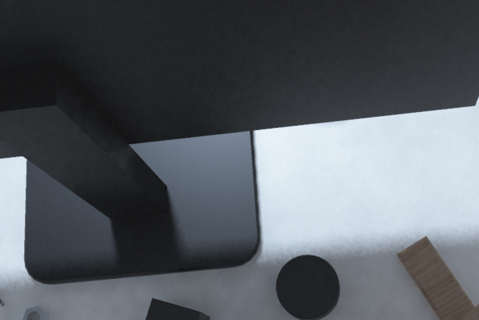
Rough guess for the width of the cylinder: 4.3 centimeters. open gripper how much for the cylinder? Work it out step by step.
Depth ≈ 64.8 cm
Endpoints: (285, 264), (331, 311)
Span in pixels = √((331 − 285)² + (311 − 264)²) = 66 px
Focal length ≈ 760 px
True span = depth × span in pixels ÷ focal length = 64.8 × 66 ÷ 760 = 5.6 cm
